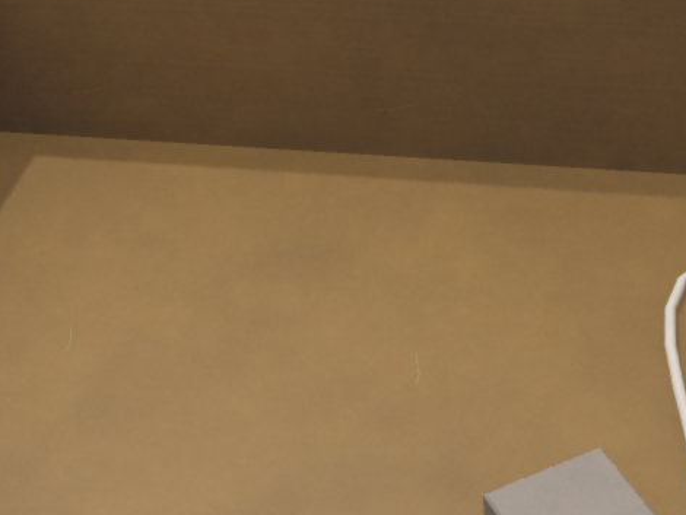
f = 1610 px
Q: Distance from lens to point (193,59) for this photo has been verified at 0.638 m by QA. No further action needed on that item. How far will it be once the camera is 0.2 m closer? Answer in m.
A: 0.438 m
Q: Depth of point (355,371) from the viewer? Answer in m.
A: ~0.549 m
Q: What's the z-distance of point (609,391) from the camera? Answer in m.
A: ~0.529 m
